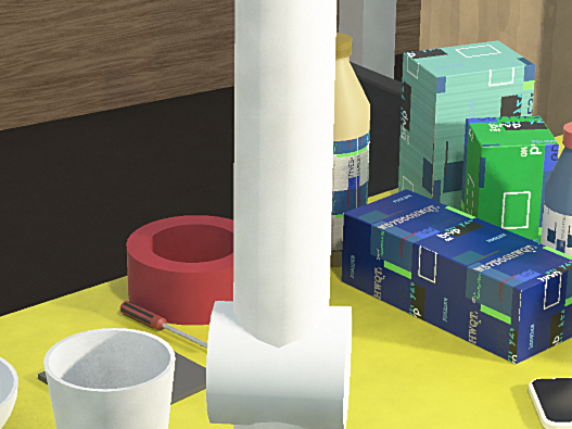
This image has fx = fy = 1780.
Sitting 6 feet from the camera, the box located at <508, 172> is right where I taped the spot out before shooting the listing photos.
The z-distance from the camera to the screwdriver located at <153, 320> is 6 feet.
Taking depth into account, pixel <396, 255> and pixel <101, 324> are 1 foot apart.
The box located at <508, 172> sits 6 feet from the camera.
